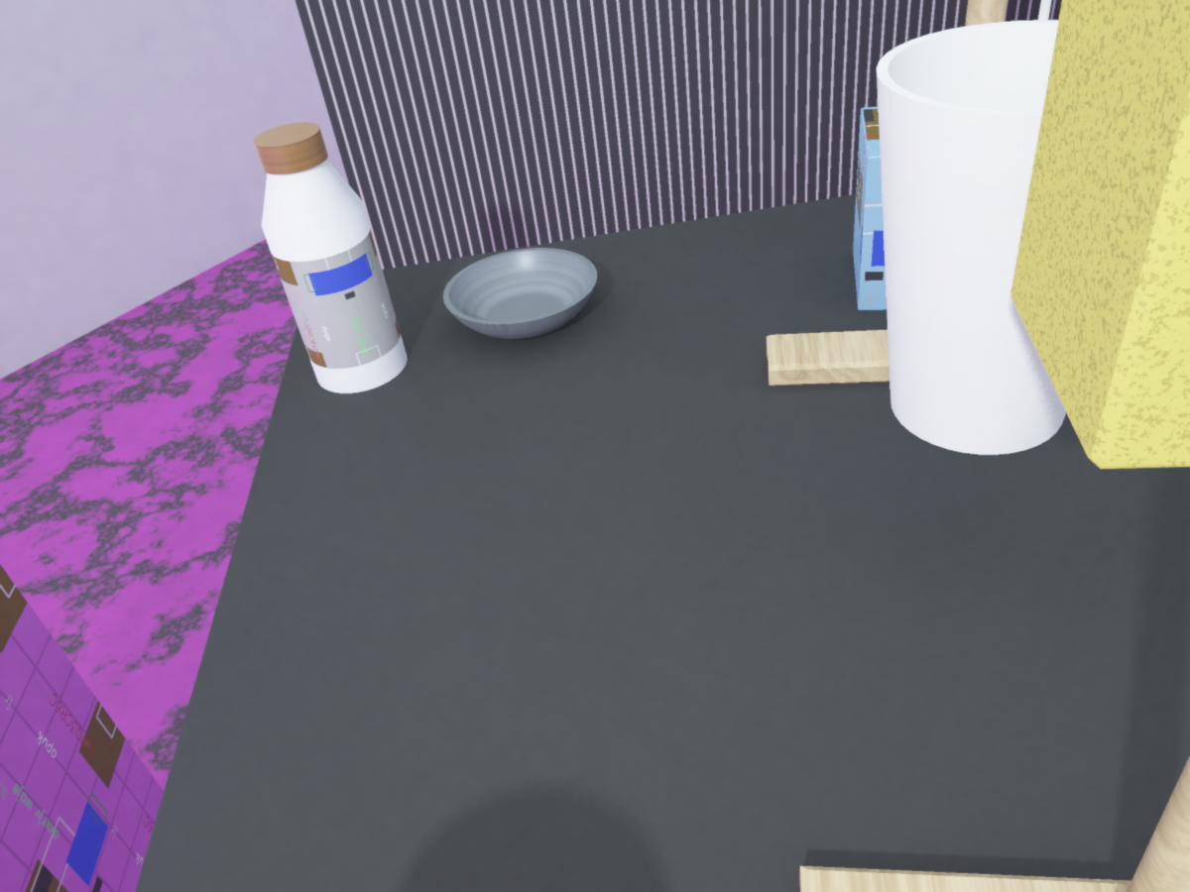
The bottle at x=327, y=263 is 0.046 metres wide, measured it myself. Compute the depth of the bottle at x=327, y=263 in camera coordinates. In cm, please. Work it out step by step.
True size = 4.6 cm (from the question)
Opposite edges: (279, 272), (373, 241)
Size in pixels = sqrt((373 - 279)^2 + (272 - 241)^2) = 99 px
Focal length: about 940 px
Depth = focal length * true size / size in pixels = 940 * 4.6 / 99 = 43.7 cm
